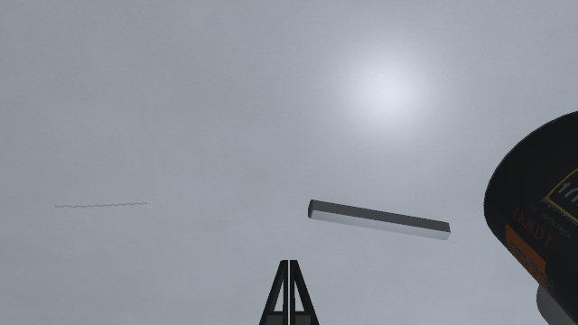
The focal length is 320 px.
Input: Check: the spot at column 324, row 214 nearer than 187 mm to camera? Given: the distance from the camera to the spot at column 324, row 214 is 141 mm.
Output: Yes
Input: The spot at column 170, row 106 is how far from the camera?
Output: ~126 mm
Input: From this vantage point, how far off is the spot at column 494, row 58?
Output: ~121 mm
